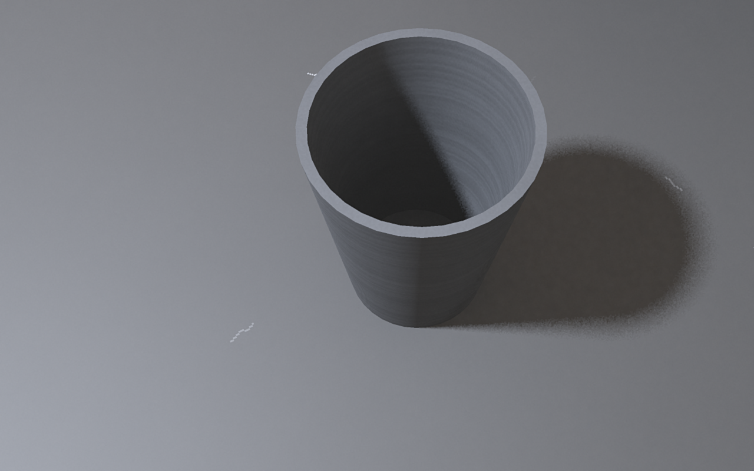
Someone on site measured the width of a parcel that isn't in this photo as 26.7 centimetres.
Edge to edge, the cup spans 6.4 centimetres.
